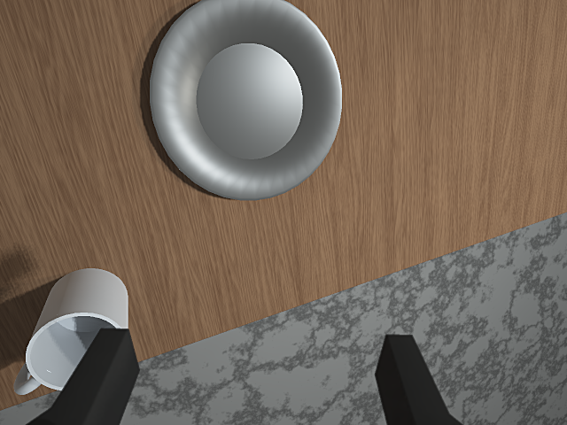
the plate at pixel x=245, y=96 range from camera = 37 centimetres
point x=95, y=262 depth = 36 centimetres
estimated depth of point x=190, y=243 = 40 centimetres
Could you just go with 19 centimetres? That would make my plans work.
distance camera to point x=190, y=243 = 40 centimetres
